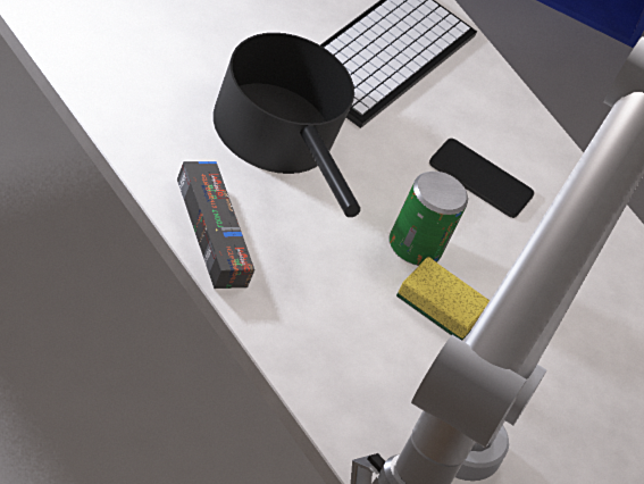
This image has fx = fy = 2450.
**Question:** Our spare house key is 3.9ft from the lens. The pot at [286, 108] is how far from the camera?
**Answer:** 10.9ft

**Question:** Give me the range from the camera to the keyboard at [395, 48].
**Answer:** 11.3ft

